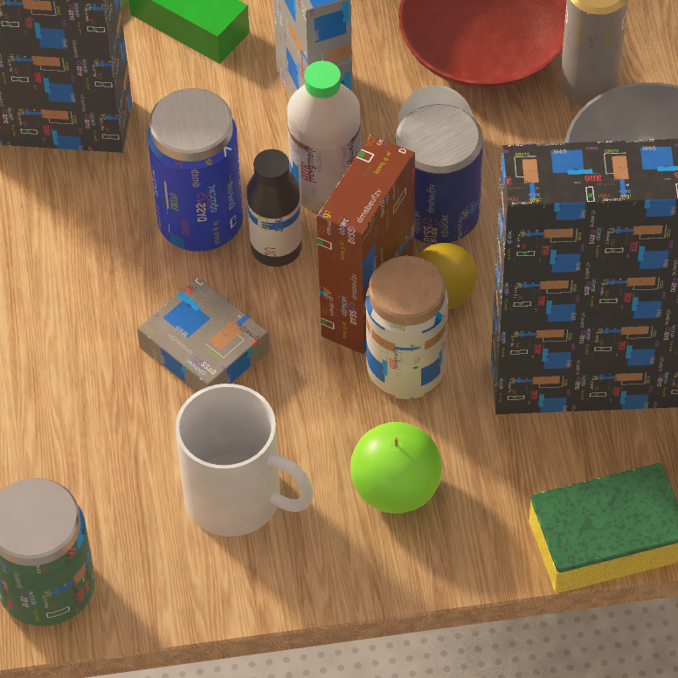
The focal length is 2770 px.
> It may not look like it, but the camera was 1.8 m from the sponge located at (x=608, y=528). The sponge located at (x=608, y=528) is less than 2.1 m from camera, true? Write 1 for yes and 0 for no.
1
